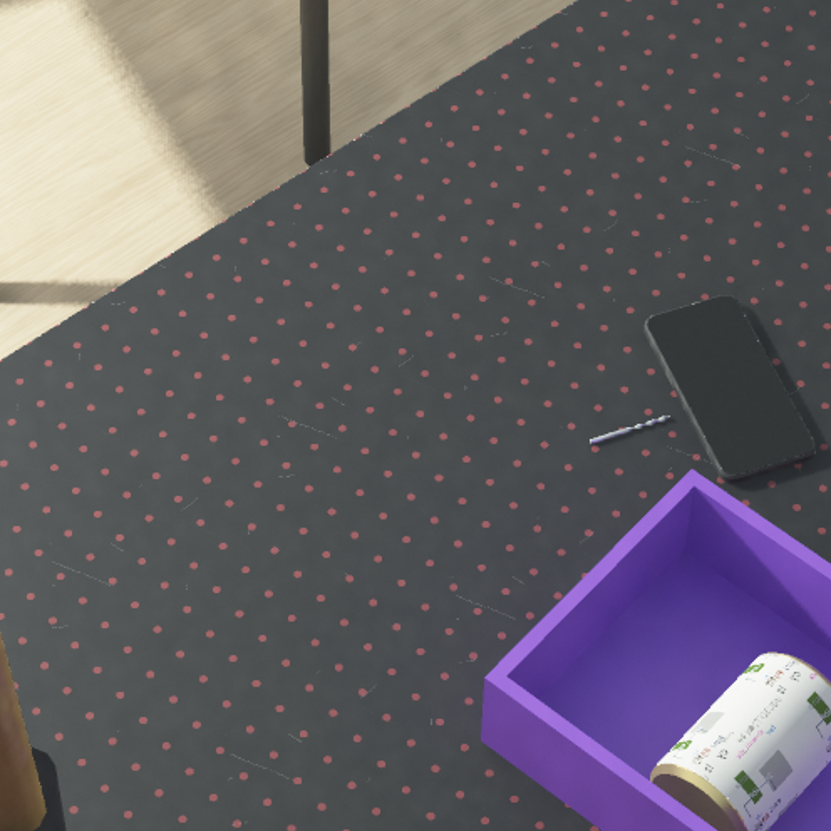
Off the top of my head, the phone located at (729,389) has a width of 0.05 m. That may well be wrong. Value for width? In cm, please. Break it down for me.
Distance from the camera ≈ 207.0 cm
Edge pixels: (686, 410), (772, 365)
Size in the image = √((772 - 686)² + (410 - 365)²) = 97 px
Focal length ≈ 3160 px
Real size = distance from the camera × size in the image / focal length = 207.0 × 97 / 3160 = 6.4 cm
